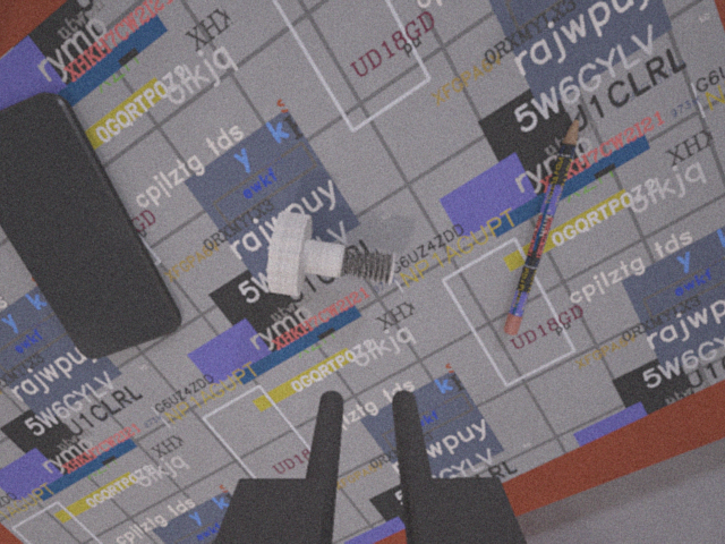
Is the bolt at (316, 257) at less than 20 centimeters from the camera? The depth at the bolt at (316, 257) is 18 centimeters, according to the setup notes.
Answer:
Yes
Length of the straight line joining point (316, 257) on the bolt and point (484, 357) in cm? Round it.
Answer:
11 centimeters
